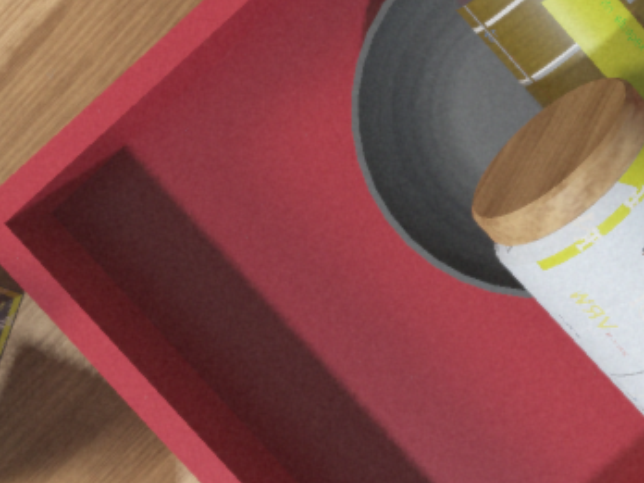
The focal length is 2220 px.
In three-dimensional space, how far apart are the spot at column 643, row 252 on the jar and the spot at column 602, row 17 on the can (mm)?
108

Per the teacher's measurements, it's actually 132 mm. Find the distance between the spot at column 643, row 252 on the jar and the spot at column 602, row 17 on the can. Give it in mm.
132

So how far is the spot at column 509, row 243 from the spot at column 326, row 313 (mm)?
215

